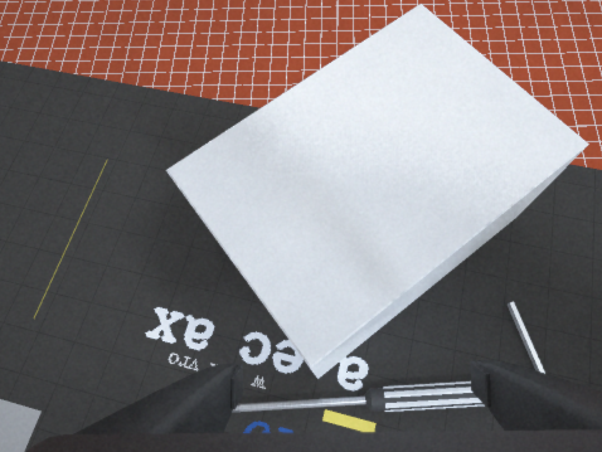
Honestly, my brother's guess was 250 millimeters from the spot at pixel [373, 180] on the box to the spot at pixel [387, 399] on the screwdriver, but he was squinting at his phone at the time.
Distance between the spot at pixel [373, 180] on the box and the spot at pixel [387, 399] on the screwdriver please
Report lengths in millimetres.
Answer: That's roughly 119 millimeters.
